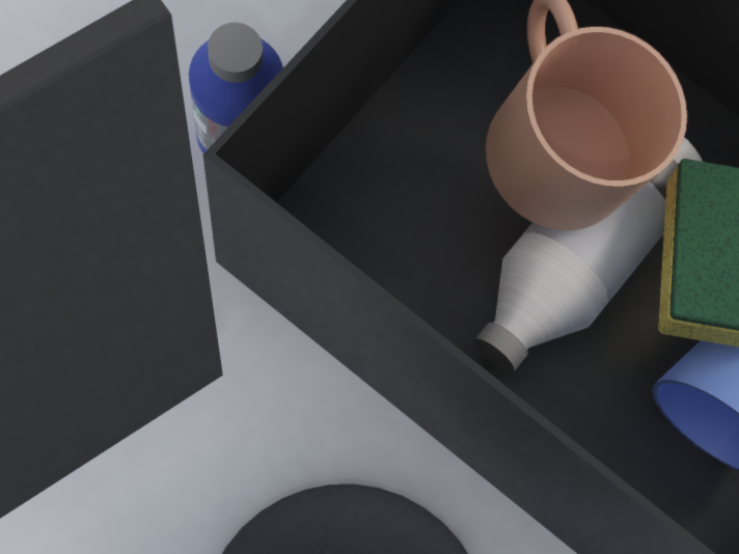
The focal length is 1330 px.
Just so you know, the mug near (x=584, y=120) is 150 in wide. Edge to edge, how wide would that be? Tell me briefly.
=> About 3.7 in, going by the photo. Is 150 in a typo?
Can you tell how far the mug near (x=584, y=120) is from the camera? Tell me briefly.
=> 30.8 in, roughly.
